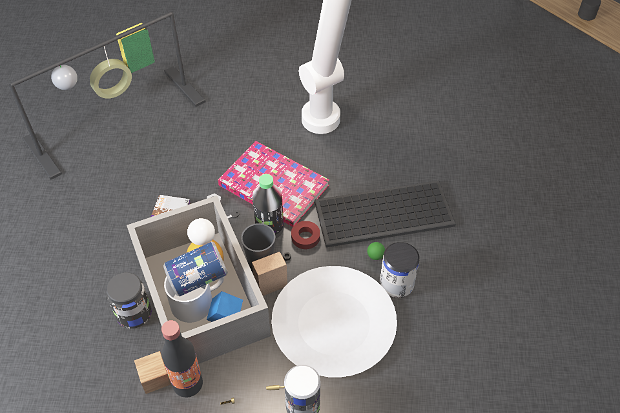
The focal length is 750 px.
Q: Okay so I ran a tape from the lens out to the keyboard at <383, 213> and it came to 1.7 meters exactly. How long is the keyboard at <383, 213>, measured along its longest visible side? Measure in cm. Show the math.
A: Depth ≈ 170.0 cm (as stated)
Endpoints: (320, 223), (447, 203)
Size in pixels = √((447 − 320)² + (223 − 203)²) = 129 px
True size = depth × size in pixels / focal length = 170.0 × 129 / 750 = 29.2 cm
